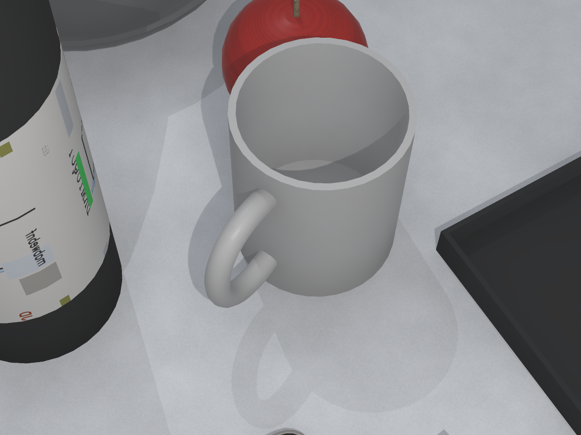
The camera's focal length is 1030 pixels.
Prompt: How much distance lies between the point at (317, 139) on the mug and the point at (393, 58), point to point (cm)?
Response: about 7.8 cm

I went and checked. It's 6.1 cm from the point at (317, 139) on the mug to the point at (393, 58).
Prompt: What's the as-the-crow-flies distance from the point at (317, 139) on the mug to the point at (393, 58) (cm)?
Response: 6.1 cm

